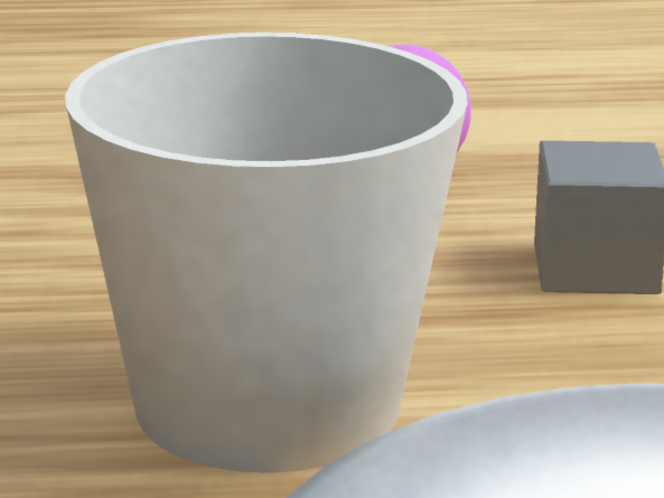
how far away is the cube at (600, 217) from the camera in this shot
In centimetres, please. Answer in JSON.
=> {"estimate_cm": 52.7}
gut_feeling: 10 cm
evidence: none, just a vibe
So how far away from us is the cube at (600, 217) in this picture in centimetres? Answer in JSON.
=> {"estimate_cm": 52.7}
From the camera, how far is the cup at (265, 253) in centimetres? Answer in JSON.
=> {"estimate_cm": 41.7}
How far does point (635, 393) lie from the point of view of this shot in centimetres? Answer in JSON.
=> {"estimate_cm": 44.3}
